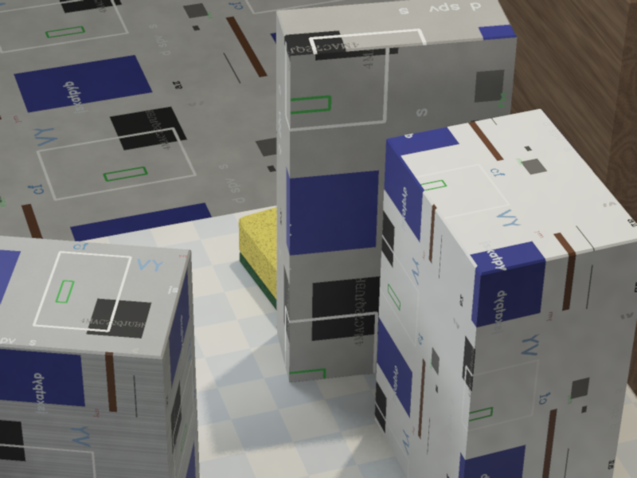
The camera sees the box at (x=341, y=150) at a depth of 0.785 metres.
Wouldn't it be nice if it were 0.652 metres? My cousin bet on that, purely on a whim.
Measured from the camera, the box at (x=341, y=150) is 0.785 metres away.
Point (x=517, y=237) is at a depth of 0.693 metres.
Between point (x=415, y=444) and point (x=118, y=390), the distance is 0.193 metres.
